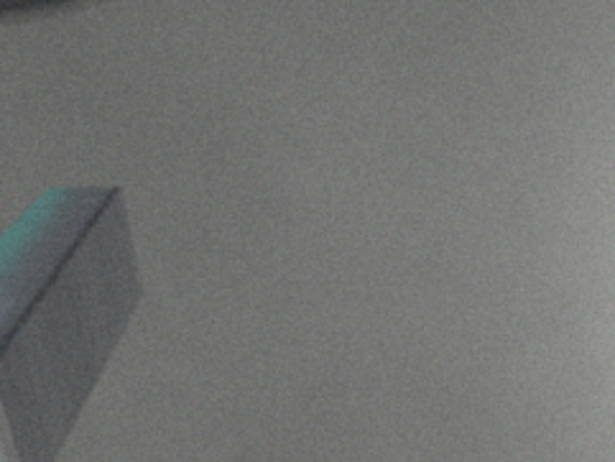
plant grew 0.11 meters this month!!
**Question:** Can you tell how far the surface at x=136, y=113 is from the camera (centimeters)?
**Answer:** About 25.2 centimeters from the camera.

